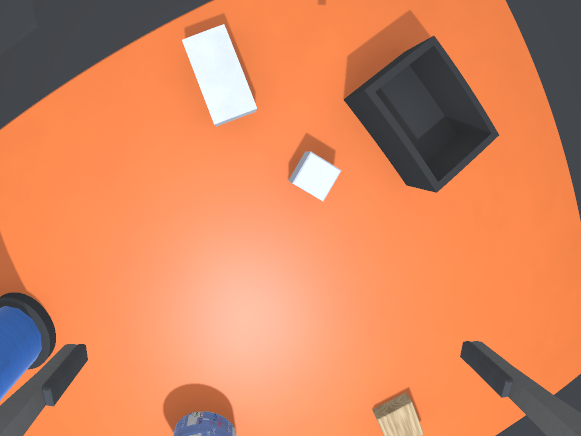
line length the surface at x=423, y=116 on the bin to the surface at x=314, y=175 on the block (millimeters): 137
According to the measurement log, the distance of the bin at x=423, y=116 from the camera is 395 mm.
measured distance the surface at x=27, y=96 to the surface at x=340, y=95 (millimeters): 1281
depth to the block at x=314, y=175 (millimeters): 361
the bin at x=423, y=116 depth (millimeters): 395
